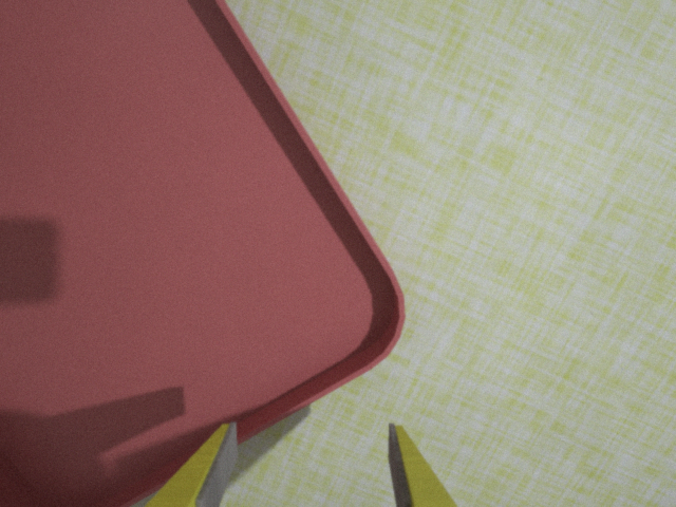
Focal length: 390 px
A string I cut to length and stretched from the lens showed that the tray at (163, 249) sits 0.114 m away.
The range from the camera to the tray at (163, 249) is 0.114 m.
